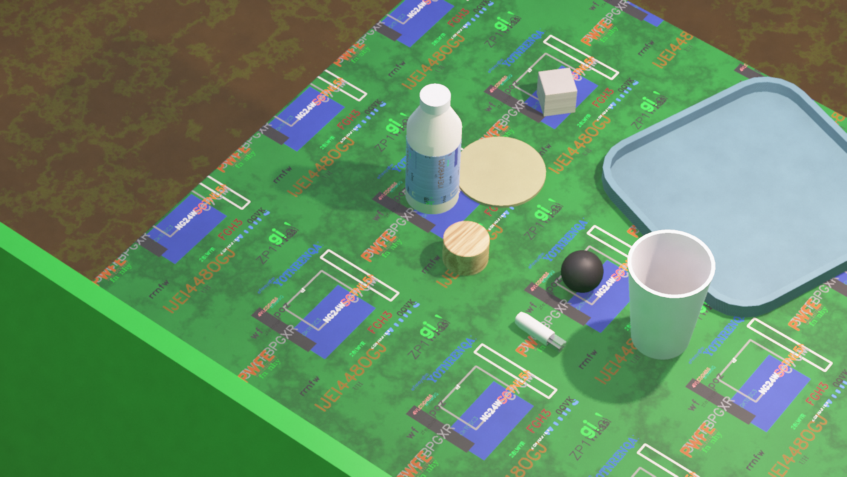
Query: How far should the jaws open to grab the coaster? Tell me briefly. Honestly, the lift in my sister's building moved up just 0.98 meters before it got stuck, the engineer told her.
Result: Maybe 0.09 meters.
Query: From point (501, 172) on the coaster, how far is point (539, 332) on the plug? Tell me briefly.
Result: Looks like 0.22 meters.
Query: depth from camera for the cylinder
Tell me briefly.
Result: Estimated at 2.46 meters.
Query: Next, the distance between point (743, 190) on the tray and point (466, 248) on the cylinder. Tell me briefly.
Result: Roughly 0.31 meters.
